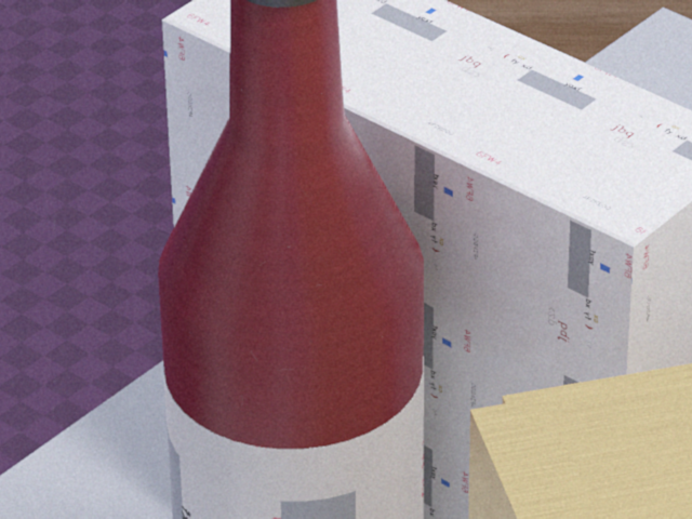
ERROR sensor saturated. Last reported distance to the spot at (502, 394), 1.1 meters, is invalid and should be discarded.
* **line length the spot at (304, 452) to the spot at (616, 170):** 0.12 meters.
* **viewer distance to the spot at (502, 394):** 0.94 meters.
